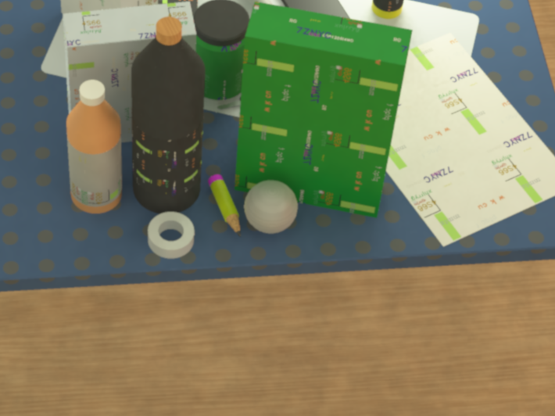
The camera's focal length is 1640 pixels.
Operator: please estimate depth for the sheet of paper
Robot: approximately 2.17 m
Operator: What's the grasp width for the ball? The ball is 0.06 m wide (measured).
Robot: 0.06 m
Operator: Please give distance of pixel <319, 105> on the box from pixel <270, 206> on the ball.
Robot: approximately 0.14 m
